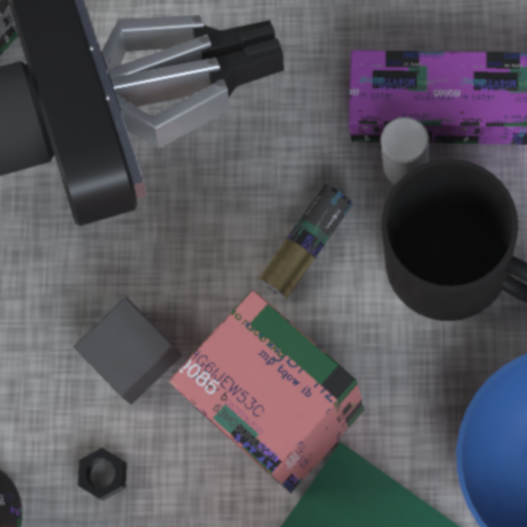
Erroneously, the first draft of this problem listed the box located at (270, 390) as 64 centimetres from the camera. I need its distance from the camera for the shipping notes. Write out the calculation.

Physical size: about 6.6 cm
Opposite edges: (229, 438), (314, 343)
Apparent size = sqrt((314 - 229)^2 + (438 - 343)^2) = 127 px
Focal length: about 1640 px
Depth = focal length * physical size / apparent size = 1640 * 6.6 / 127 = 85.2 cm
